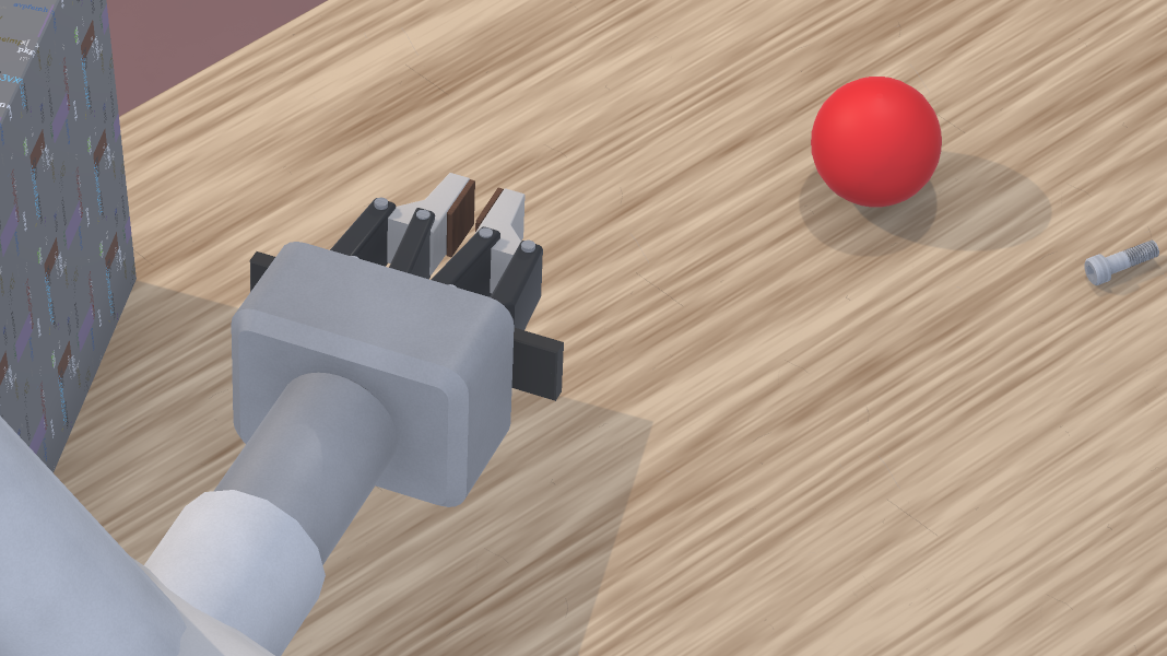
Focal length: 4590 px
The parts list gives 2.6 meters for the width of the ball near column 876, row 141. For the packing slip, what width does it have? That 2.6 meters doesn't fit this picture. I'd estimate 0.06 meters.
